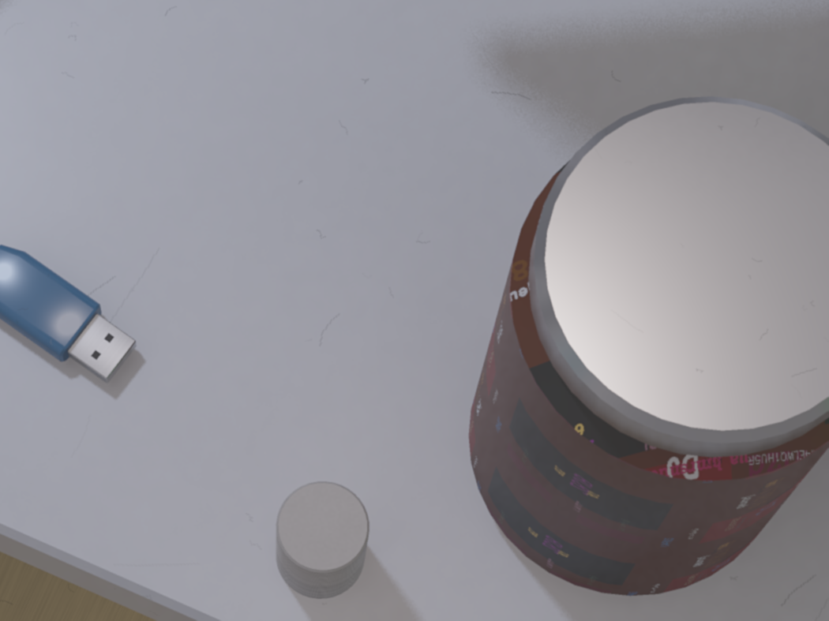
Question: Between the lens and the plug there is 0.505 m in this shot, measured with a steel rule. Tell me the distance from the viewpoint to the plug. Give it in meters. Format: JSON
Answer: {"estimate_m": 0.505}

